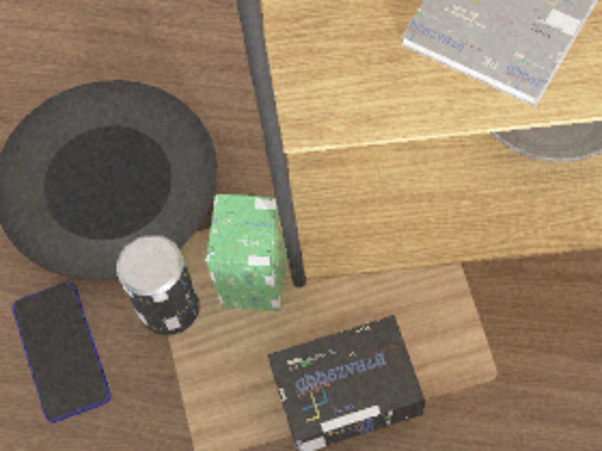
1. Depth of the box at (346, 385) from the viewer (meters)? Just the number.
1.25
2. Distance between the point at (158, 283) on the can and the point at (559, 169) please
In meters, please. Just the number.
0.47
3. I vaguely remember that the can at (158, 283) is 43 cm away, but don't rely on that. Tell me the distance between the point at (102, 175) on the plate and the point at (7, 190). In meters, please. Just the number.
0.11
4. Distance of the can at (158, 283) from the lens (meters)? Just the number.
1.23
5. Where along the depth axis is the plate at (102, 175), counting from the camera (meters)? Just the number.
1.43
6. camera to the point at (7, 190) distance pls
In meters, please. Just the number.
1.41
